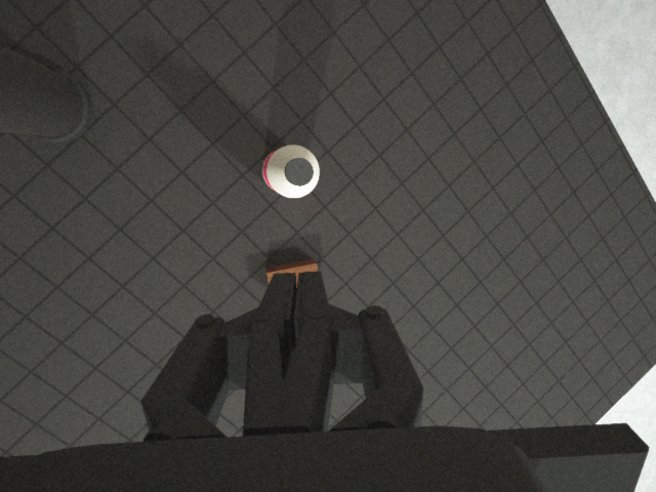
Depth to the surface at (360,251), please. 60.8 cm
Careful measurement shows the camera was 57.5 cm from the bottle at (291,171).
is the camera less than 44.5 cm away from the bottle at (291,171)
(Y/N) N
